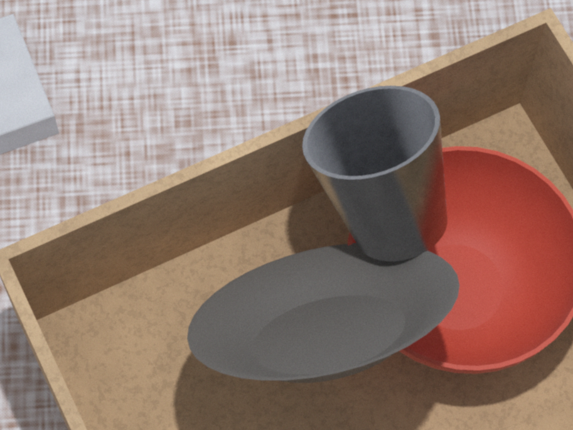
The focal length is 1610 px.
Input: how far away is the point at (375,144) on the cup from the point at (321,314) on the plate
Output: 4.6 inches
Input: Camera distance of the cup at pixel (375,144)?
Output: 41.2 inches
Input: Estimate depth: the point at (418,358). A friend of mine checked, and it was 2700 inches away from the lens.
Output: About 40.5 inches, going by the photo. Is 2700 inches a typo?
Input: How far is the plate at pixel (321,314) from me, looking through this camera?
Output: 40.1 inches
